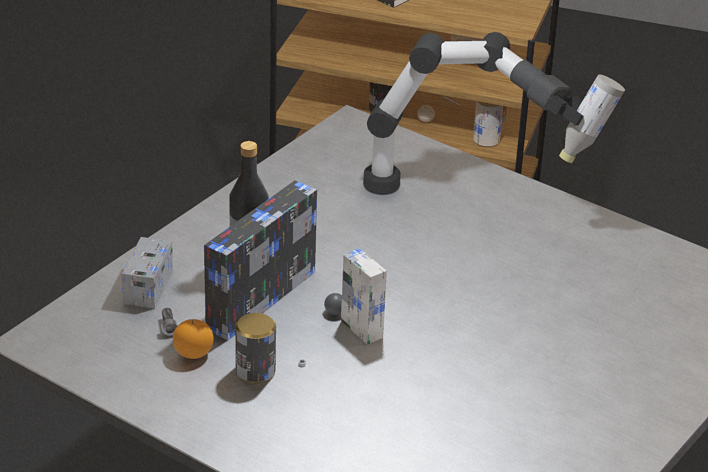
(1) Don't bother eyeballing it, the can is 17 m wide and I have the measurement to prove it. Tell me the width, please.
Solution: About 0.07 m, going by the photo. Is 17 m a typo?
